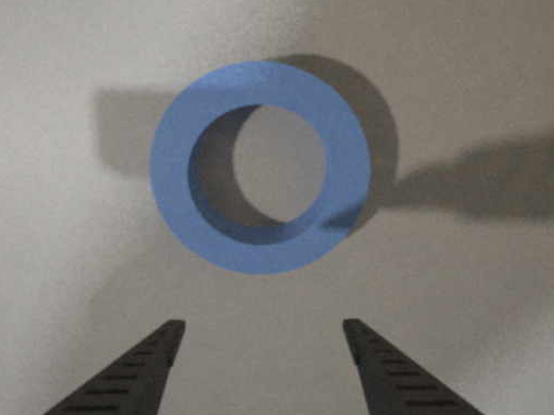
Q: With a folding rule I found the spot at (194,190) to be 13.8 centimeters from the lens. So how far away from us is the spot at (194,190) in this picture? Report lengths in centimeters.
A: 13.8 centimeters.
